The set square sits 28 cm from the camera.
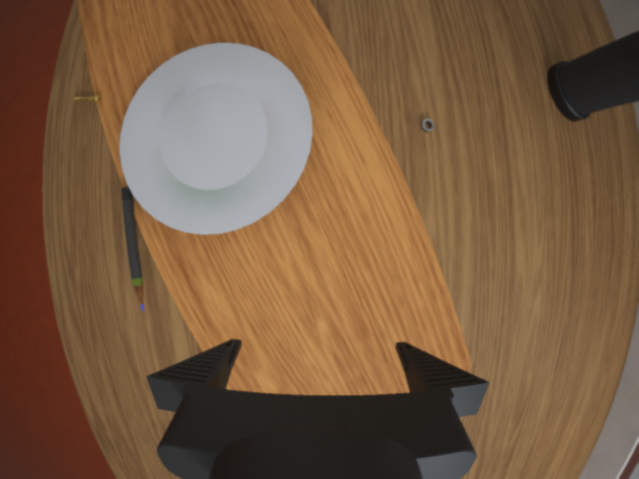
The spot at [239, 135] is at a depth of 26.8 cm.
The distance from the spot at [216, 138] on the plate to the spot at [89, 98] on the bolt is 16.5 cm.
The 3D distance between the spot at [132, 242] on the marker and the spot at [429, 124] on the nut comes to 32 cm.
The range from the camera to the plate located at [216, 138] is 26.6 cm.
